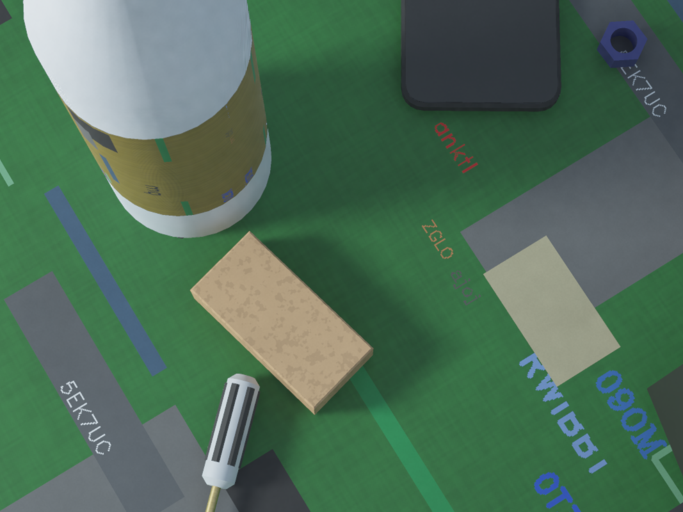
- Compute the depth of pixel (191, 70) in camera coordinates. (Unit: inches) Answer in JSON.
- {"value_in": 19.3}
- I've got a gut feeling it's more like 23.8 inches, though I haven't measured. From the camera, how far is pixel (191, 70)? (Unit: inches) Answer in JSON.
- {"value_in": 19.3}
